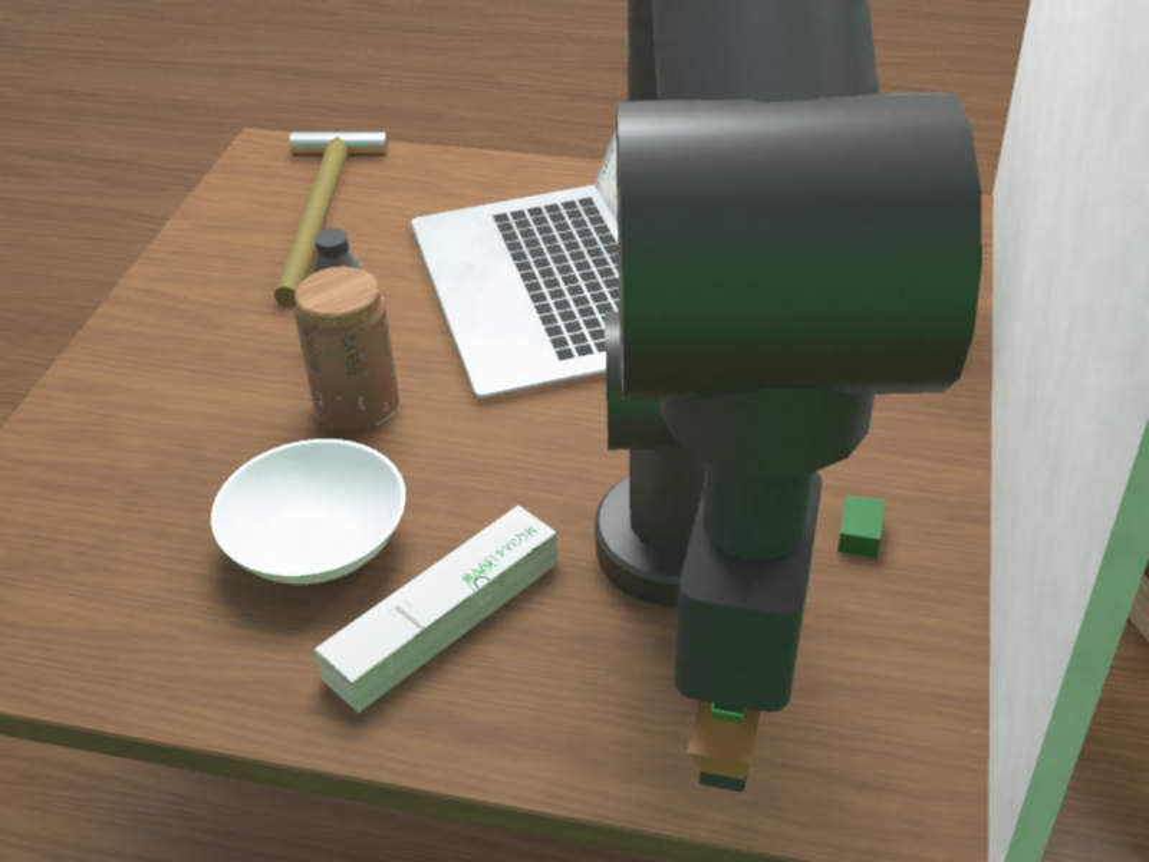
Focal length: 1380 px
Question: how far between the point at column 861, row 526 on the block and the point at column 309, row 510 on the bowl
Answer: 456 millimeters

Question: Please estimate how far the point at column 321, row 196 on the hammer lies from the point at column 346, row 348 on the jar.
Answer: 381 millimeters

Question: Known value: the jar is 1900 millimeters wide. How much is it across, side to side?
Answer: About 77 millimeters, going by the photo. Is 1900 millimeters a typo?

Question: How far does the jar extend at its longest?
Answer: 145 millimeters

